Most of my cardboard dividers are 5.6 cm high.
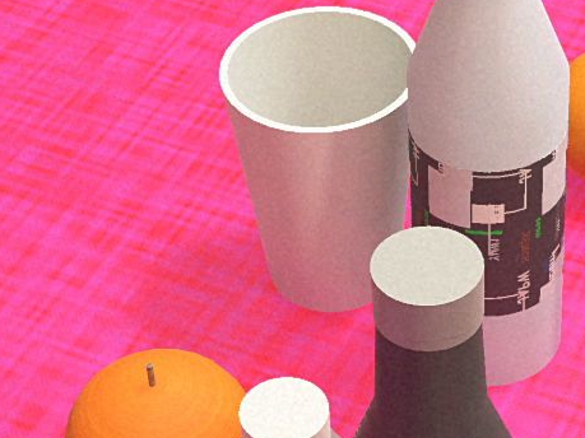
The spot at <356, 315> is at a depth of 83.3 cm.
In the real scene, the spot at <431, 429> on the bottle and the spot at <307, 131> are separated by 23.3 cm, point to point.
